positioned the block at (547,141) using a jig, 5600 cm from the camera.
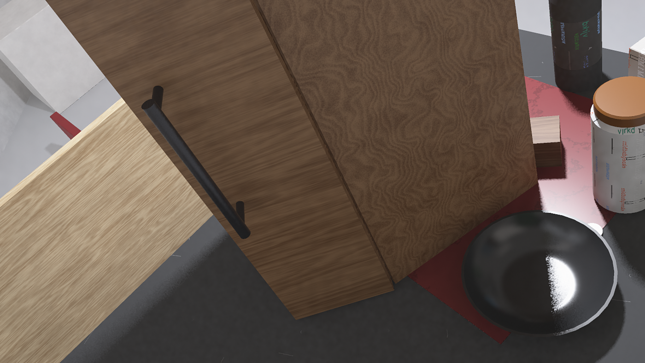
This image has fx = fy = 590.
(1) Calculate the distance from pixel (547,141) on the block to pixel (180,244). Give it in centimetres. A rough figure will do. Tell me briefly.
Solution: Straight line: 72 cm.
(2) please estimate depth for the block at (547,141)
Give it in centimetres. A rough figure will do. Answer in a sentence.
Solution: About 71 cm, going by the photo. Is 5600 cm a typo?
